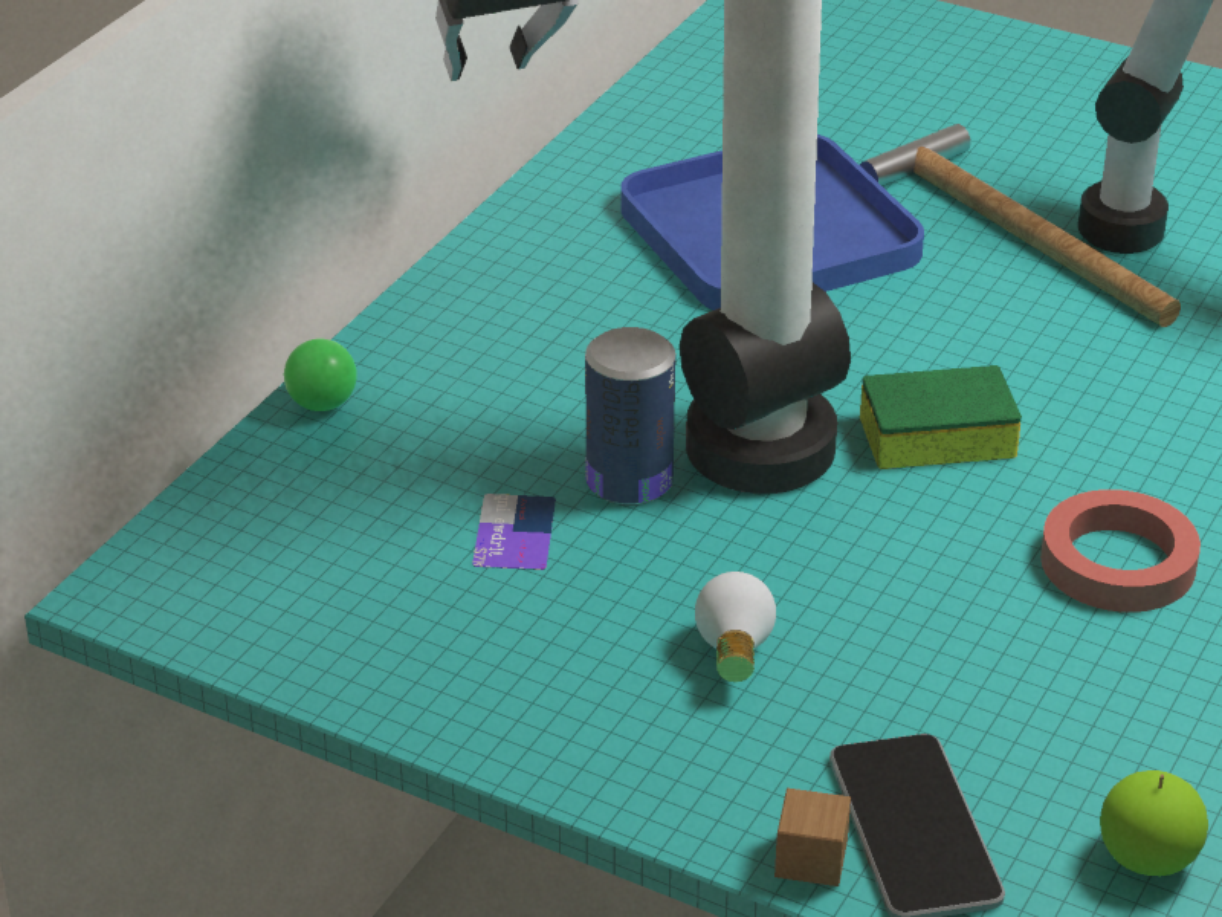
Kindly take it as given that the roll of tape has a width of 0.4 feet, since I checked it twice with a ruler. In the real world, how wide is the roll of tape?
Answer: 0.4 feet
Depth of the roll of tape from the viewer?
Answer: 6.9 feet
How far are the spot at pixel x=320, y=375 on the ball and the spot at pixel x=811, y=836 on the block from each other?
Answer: 2.2 feet
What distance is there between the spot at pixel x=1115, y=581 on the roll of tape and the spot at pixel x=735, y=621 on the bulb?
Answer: 1 foot
